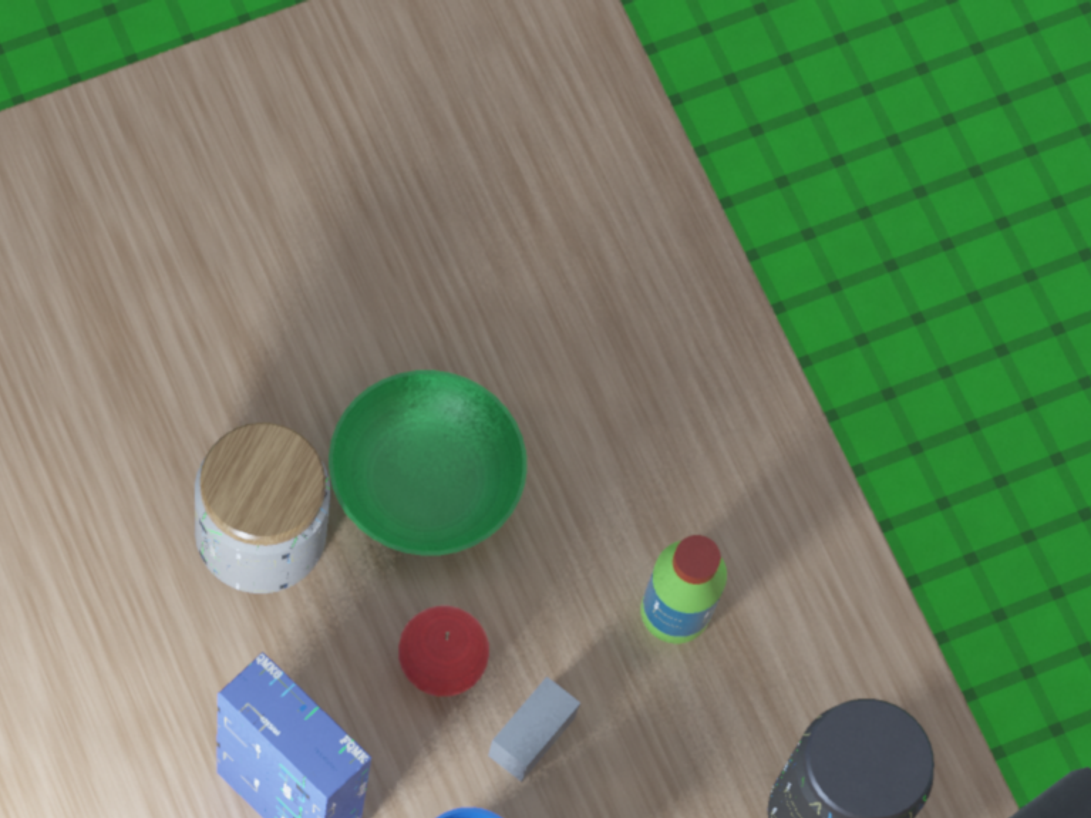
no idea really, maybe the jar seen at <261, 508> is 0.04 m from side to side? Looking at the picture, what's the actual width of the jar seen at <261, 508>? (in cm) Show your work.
Depth ≈ 224.2 cm
Edge pixels: (195, 507), (327, 507)
Span in pixels = 327 − 195 = 132 px
Focal length ≈ 3420 px
True span = depth × span in pixels / focal length = 224.2 × 132 / 3420 = 8.7 cm
